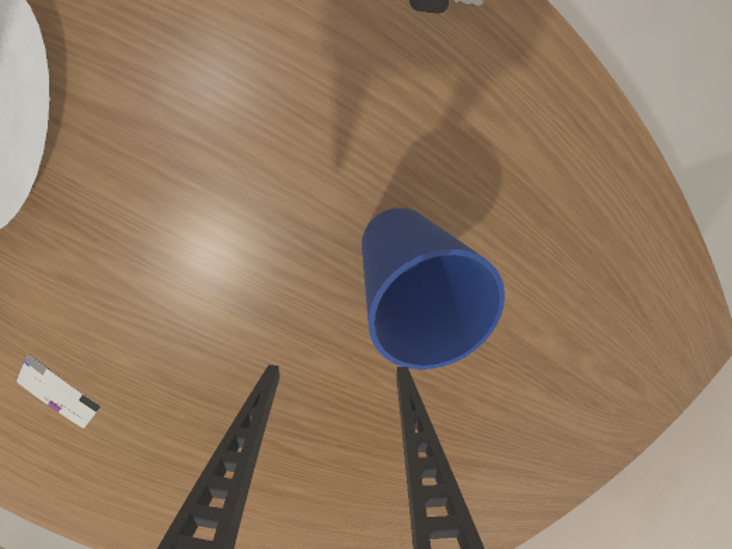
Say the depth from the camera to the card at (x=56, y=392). Approximately 0.269 metres.
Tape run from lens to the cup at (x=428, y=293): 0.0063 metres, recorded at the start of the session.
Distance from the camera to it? Roughly 0.241 metres. The 0.0063 metres figure must have the wrong number or unit.
